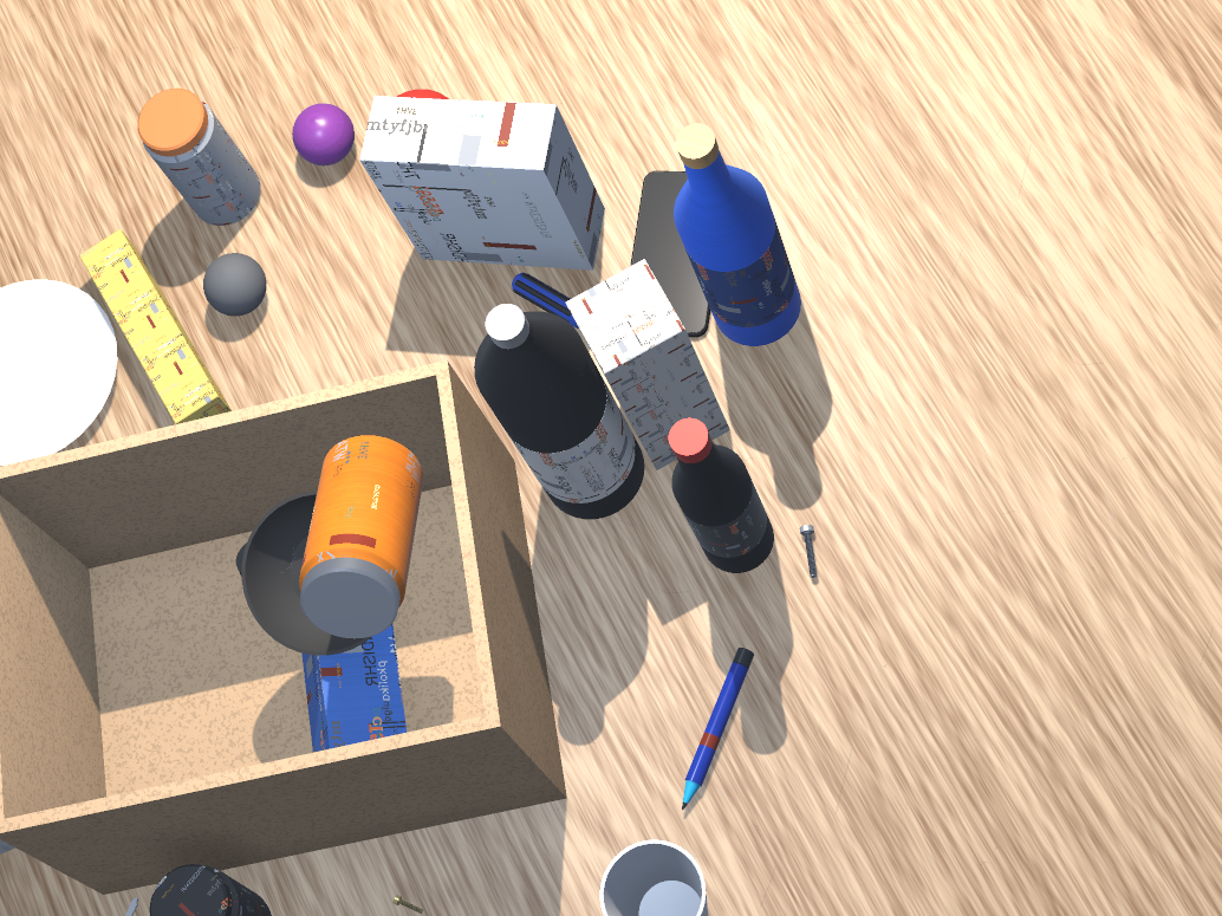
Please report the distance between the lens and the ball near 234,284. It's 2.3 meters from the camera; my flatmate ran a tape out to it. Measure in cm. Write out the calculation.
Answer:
Distance ≈ 230.0 cm, as given
No estimate is needed, so the answer is 230.0 cm.
